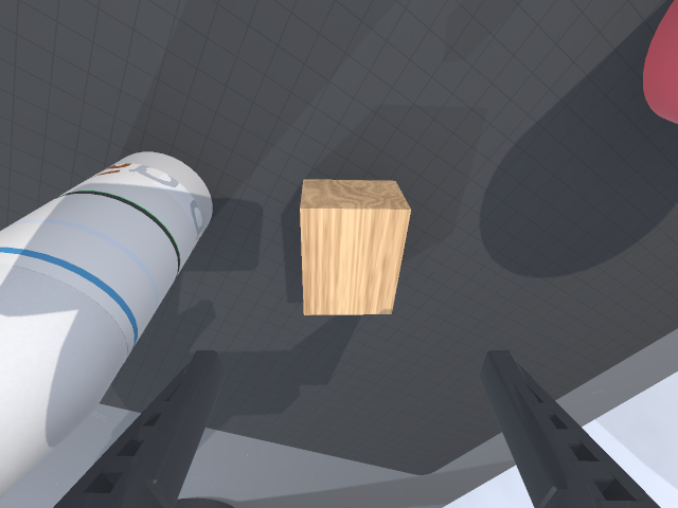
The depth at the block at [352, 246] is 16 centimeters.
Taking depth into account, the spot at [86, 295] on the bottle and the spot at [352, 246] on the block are 10.8 centimeters apart.
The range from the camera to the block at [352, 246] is 16 centimeters.
